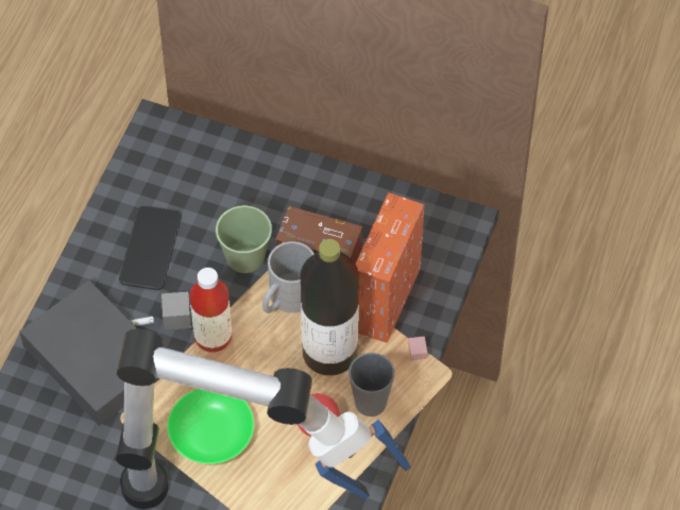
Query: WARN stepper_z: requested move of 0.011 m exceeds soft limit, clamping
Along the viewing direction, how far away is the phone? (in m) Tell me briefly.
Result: The camera depth at the phone is 3.56 m.
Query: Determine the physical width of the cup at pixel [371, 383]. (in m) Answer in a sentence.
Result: The true width of the cup at pixel [371, 383] is 0.06 m.
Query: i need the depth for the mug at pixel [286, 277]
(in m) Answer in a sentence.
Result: The mug at pixel [286, 277] has a depth from the camera of 3.54 m.
